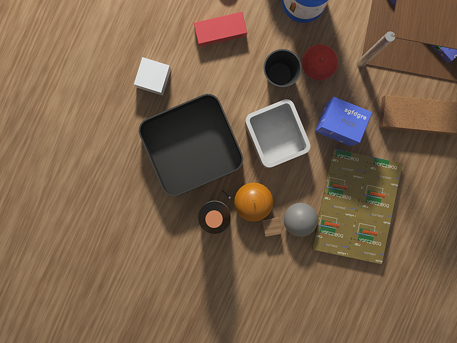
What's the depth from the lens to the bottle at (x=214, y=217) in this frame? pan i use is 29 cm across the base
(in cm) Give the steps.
Physical size ≈ 5.8 cm
Edges: (199, 224), (228, 210)
Apparent size = sqrt((228 - 199)^2 + (224 - 210)^2) = 32 px
Focal length ≈ 900 px
Distance = focal length * physical size / apparent size = 900 * 5.8 / 32 = 163.1 cm
